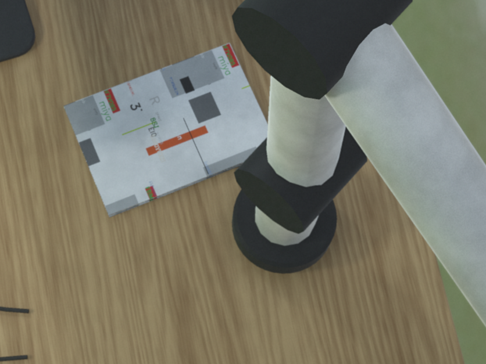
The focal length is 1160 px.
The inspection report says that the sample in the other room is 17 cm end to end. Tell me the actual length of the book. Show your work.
Depth ≈ 128.6 cm
Opposite edges: (86, 161), (253, 95)
Size in the image = sqrt((253 - 86)^2 + (161 - 95)^2) = 180 px
Real size = depth * size in the image / focal length = 128.6 * 180 / 1160 = 20.0 cm
